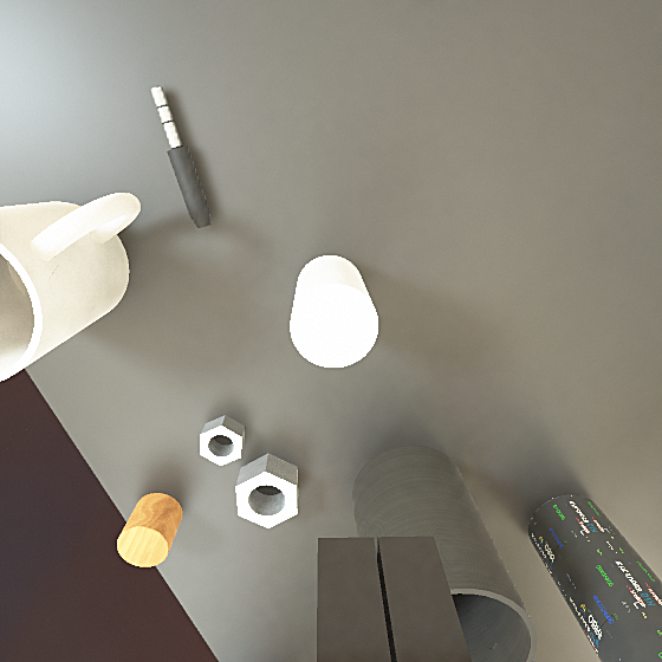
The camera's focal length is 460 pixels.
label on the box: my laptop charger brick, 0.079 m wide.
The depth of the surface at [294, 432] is 0.302 m.
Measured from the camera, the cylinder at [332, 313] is 0.2 m away.
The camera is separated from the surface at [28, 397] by 0.684 m.
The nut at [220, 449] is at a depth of 0.298 m.
